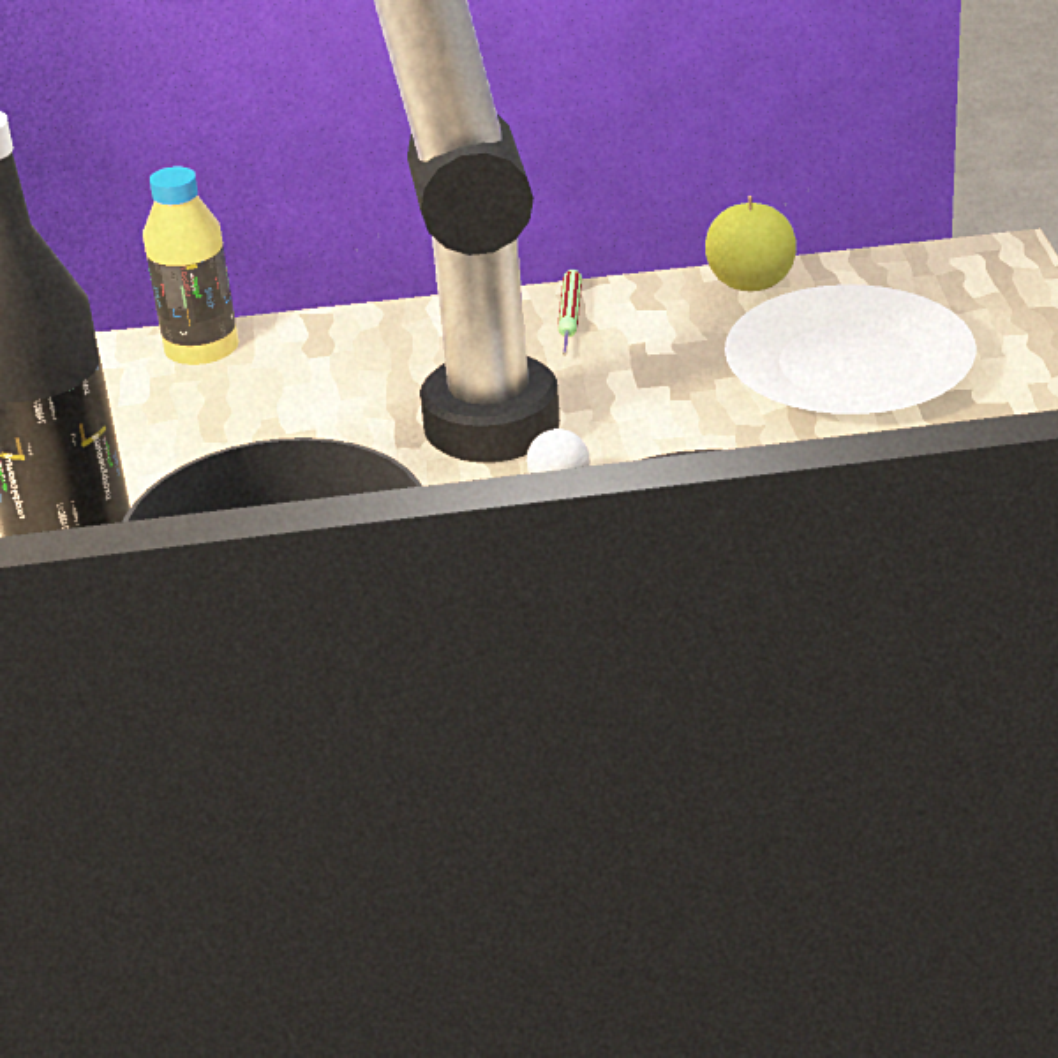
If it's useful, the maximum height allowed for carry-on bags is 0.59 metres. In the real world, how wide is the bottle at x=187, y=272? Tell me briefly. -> 0.05 metres
